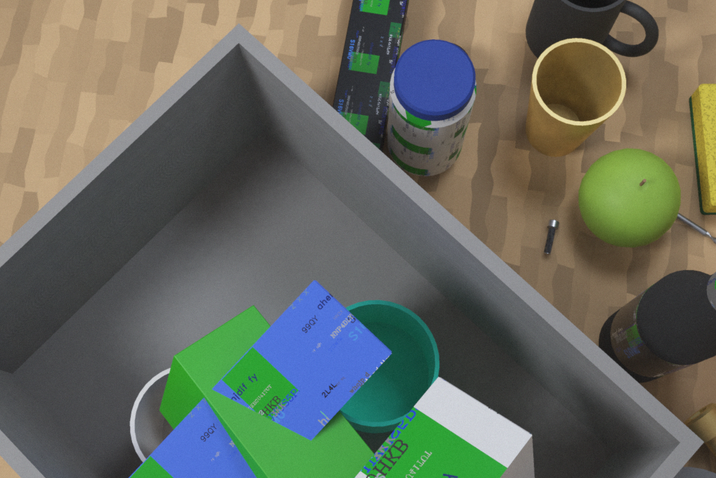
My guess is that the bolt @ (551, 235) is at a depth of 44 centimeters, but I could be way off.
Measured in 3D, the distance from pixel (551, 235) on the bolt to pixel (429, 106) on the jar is 18 centimeters.
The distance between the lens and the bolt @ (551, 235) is 80 centimeters.
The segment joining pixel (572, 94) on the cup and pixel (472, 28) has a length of 11 centimeters.
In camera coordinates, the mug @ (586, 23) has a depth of 76 centimeters.
